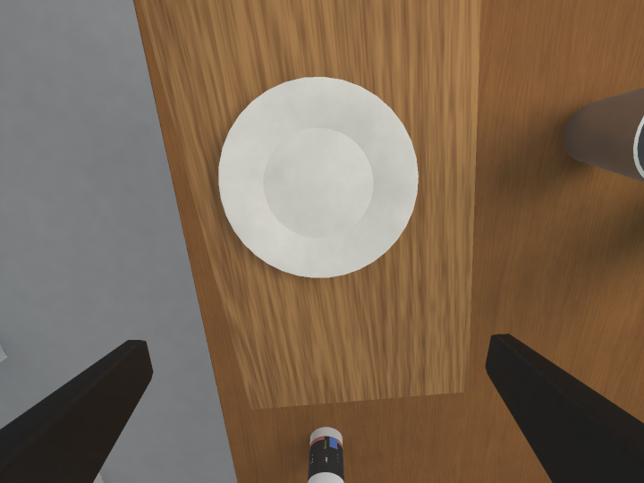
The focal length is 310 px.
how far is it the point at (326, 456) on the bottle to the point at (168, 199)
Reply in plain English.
Measured in 3D, the distance from the point at (326, 456) on the bottle to the point at (168, 199) is 94.3 centimetres.
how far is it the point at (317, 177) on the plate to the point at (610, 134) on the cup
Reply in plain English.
The 3D distance between the point at (317, 177) on the plate and the point at (610, 134) on the cup comes to 26.4 centimetres.
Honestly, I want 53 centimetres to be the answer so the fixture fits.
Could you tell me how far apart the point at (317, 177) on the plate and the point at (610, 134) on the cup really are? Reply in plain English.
Between the point at (317, 177) on the plate and the point at (610, 134) on the cup, the distance is 26.4 centimetres.
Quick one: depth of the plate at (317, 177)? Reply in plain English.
The distance between the lens and the plate at (317, 177) is 34.5 centimetres.
